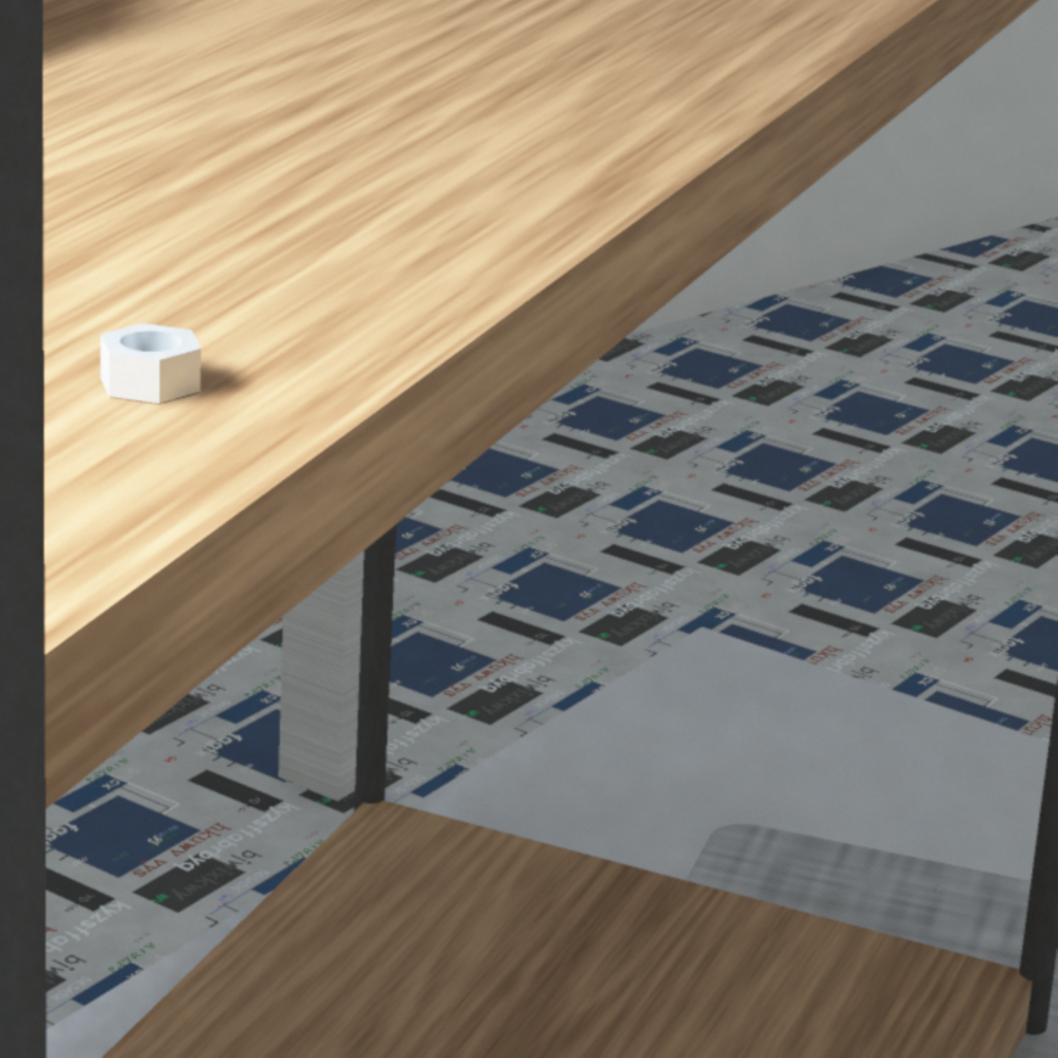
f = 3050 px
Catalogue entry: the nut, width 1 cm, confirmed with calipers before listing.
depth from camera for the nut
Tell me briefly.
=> 30.5 cm.
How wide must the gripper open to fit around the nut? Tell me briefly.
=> 1 cm wide.
